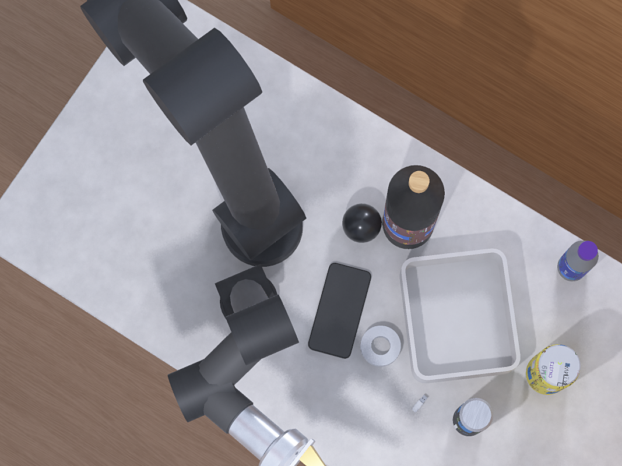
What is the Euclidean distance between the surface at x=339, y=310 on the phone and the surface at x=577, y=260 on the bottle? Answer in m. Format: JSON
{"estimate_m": 0.4}

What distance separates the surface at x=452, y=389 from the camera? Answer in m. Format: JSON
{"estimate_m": 2.28}

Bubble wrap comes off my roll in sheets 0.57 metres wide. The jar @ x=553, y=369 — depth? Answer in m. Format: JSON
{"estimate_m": 2.15}

